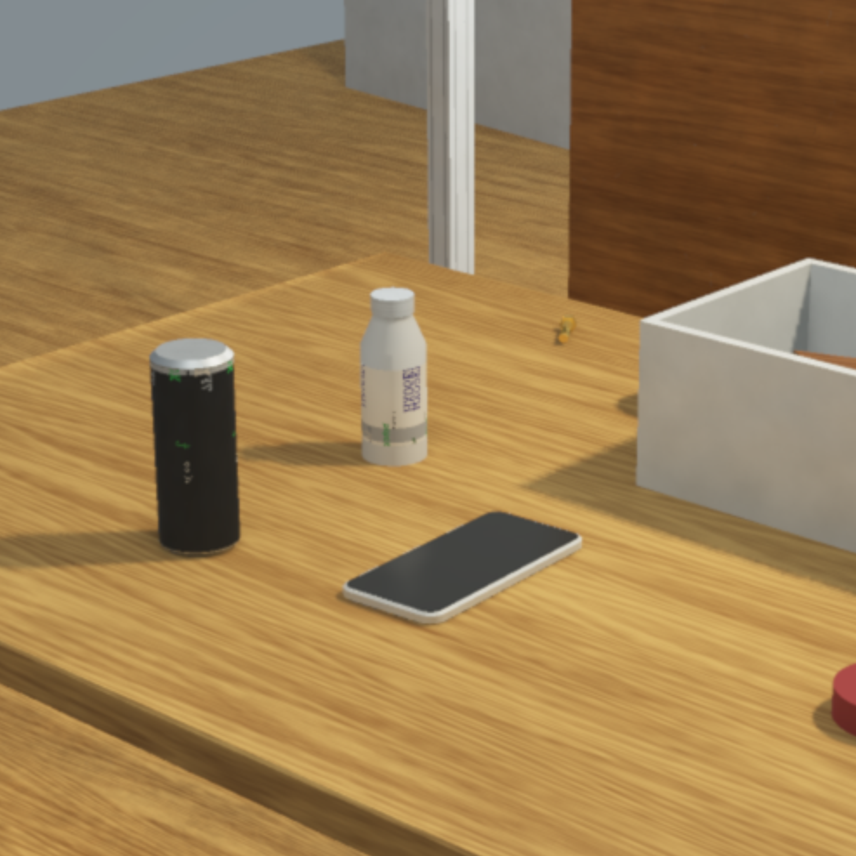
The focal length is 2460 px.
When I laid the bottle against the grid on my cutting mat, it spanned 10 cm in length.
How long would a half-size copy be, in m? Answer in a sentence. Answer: That would be 0.05 m.
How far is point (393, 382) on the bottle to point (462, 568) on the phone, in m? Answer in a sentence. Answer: It comes to 0.17 m.
